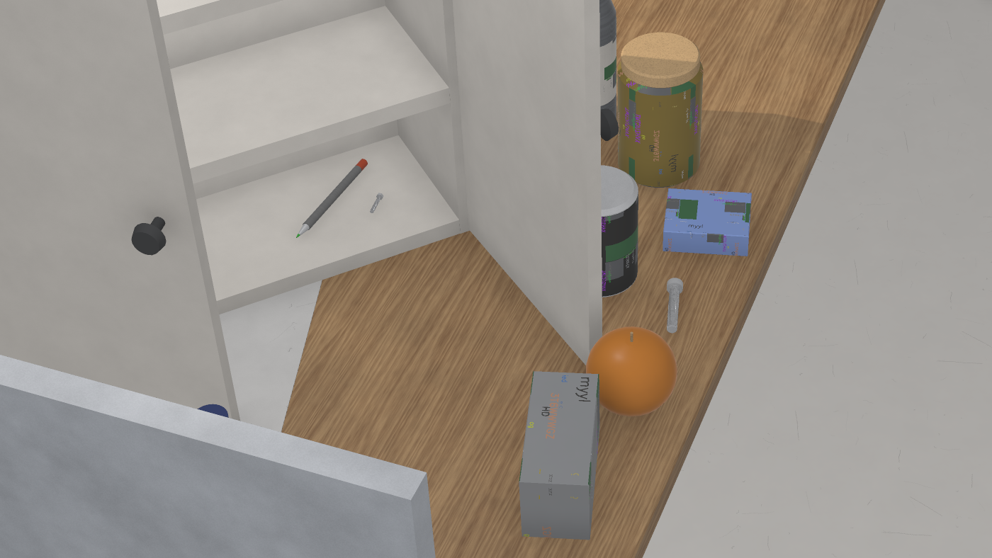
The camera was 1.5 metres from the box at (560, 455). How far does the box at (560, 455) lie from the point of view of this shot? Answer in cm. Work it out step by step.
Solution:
Distance = 150.0 cm (as stated)
Answer: 150.0 cm
